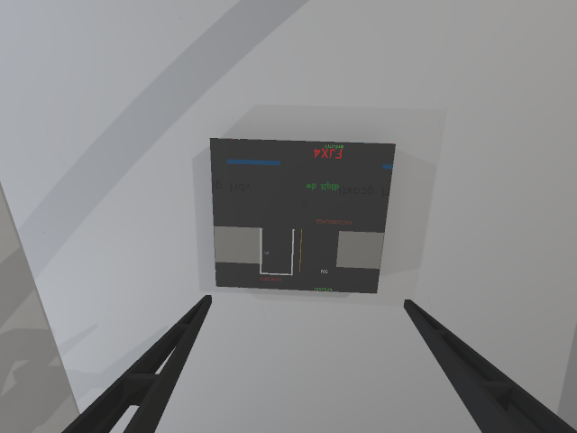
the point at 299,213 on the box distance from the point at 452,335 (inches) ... 9.7
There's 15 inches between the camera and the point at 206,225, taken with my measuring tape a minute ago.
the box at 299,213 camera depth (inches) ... 13
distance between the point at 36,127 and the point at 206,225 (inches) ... 9.8
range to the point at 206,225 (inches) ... 15
